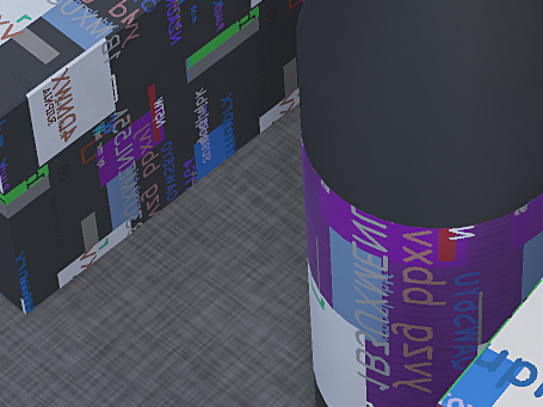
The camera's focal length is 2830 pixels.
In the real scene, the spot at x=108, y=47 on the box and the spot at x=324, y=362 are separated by 12.3 cm, point to point.
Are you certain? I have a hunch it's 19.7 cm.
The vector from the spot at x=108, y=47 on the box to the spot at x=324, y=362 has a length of 12.3 cm.
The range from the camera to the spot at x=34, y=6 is 88.8 cm.
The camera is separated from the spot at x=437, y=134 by 72.9 cm.
